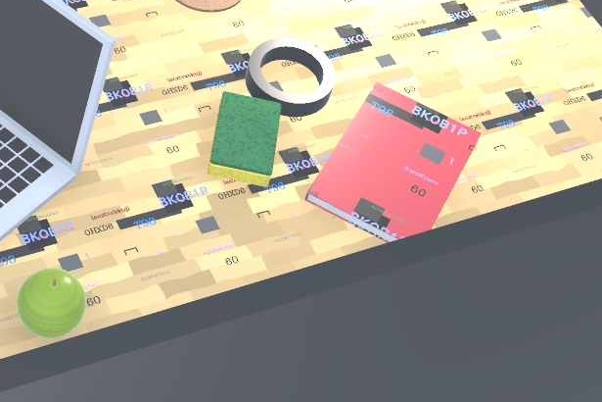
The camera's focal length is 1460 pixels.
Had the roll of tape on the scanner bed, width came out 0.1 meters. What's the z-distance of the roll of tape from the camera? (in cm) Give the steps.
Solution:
Physical span = 10.0 cm (your figure)
Edges: (249, 63), (331, 91)
Apparent span = sqrt((331 - 249)^2 + (91 - 63)^2) = 87 px
Depth = focal length * physical span / apparent span = 1460 * 10.0 / 87 = 167.8 cm
